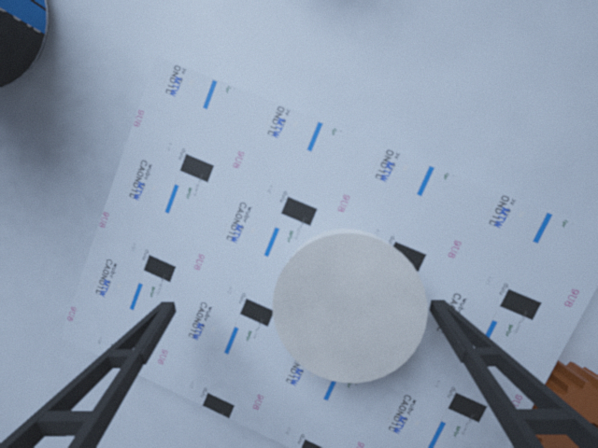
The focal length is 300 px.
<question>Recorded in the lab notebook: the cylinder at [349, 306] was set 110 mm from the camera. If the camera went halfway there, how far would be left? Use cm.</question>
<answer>That comes to 5.5 centimeters.</answer>
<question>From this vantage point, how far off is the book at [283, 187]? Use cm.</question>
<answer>The depth is 12.9 centimeters.</answer>
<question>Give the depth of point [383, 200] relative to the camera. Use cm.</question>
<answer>Depth: 12.5 centimeters.</answer>
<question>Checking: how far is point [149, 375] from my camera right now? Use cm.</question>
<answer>14.1 centimeters.</answer>
